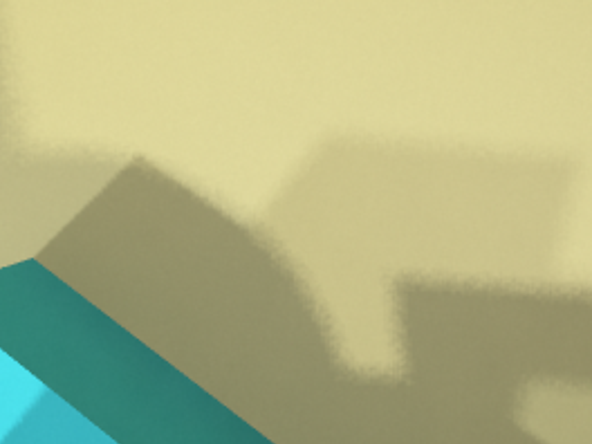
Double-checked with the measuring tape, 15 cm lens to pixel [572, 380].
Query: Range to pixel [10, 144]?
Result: ~15.7 cm
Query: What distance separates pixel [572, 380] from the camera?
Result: 15 cm
